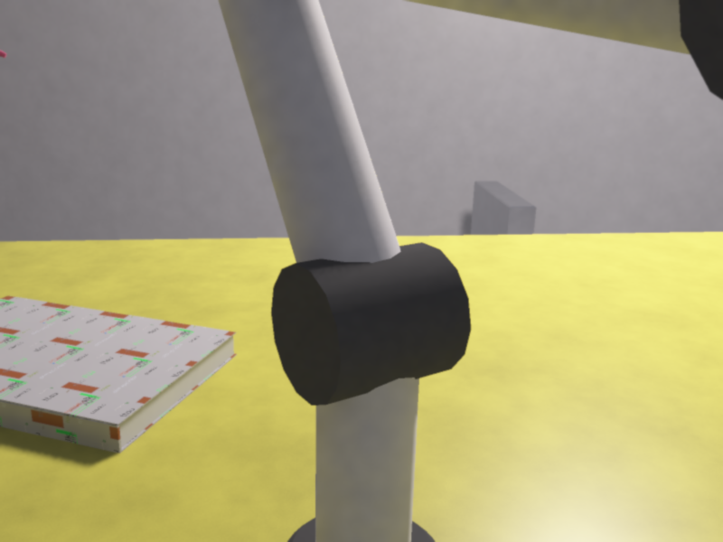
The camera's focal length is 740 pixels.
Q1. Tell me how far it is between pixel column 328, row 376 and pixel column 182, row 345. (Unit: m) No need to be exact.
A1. The straight-line distance between pixel column 328, row 376 and pixel column 182, row 345 is 0.34 m.

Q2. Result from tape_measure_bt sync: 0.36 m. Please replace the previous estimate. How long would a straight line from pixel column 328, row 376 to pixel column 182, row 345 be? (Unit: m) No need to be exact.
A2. From pixel column 328, row 376 to pixel column 182, row 345 it is 0.36 m.

